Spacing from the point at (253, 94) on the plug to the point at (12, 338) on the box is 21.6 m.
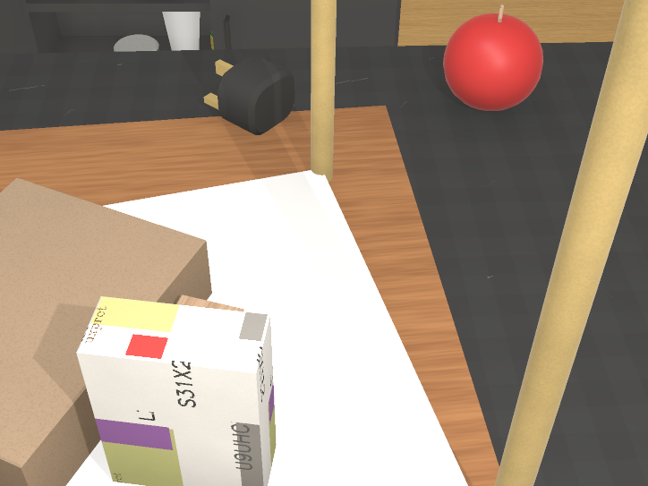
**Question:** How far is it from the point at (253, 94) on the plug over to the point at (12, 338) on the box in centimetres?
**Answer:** That 21.6 m doesn't fit this picture. I'd estimate 21.6 cm.

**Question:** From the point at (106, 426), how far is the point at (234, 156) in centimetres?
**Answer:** about 23.2 cm

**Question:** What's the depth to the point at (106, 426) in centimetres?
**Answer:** about 33.2 cm

